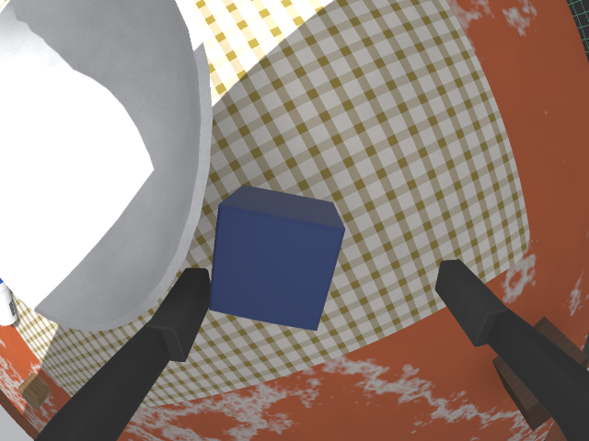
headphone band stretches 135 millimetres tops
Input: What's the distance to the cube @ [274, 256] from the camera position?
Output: ~84 millimetres
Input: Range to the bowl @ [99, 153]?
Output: ~109 millimetres
